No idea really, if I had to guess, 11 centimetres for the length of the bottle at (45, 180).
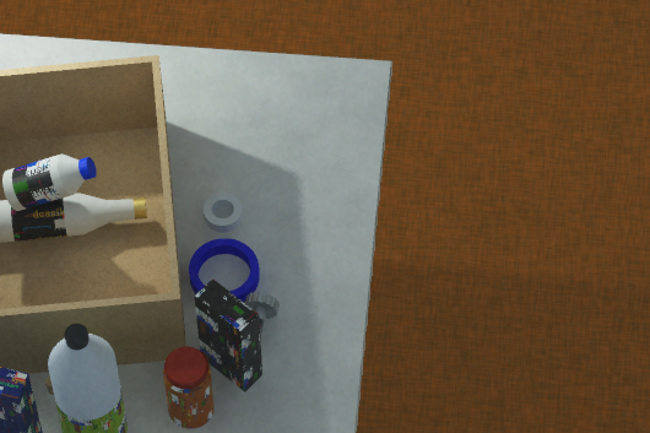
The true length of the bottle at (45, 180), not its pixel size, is 13 centimetres.
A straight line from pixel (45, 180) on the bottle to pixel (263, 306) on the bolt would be 35 centimetres long.
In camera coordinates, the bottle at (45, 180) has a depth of 340 centimetres.
